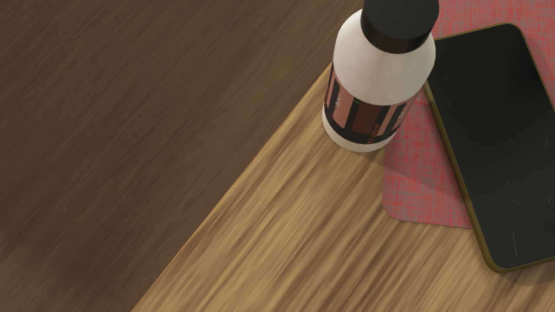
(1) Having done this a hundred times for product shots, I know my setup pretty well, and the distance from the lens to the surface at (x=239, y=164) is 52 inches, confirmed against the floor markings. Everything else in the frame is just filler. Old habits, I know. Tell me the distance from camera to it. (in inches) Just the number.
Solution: 52
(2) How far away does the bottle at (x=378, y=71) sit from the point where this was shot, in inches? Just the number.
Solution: 13
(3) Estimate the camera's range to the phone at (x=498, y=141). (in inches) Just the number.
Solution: 17.2
